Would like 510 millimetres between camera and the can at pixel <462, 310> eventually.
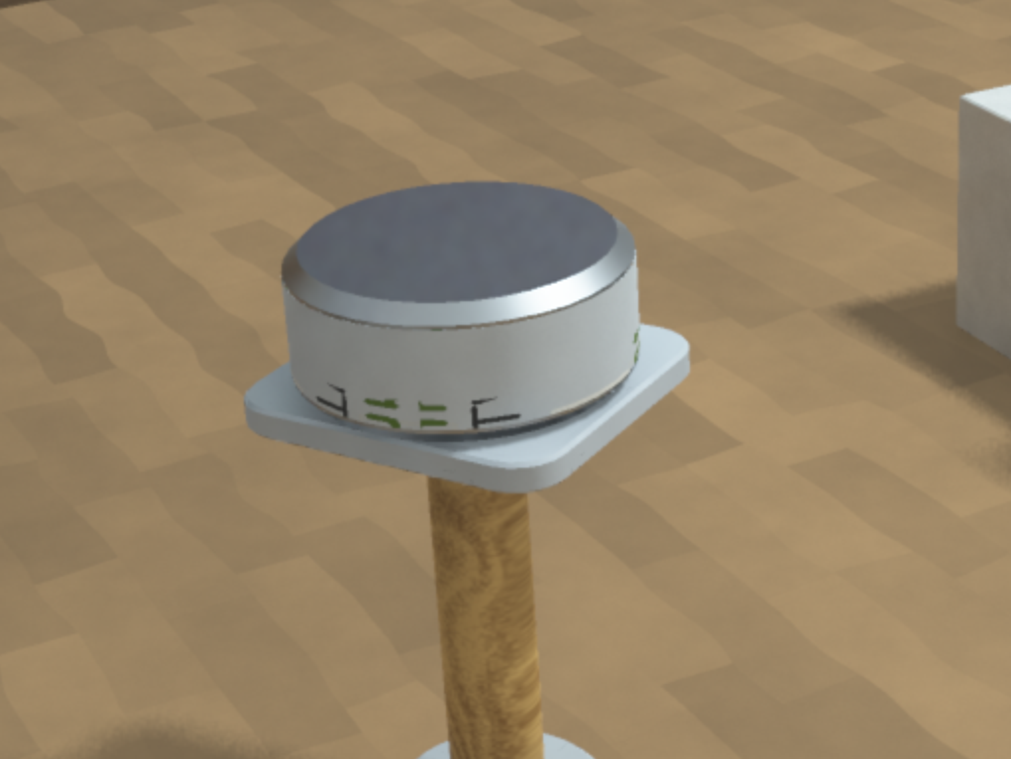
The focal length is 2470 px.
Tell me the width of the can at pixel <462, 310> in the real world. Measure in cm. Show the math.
Distance ~ 58.1 cm
Edges: (285, 319), (638, 304)
Apparent span = sqrt((638 - 285)**2 + (319 - 304)**2) = 353 px
True span = distance * apparent span / focal length = 58.1 * 353 / 2470 = 8.3 cm
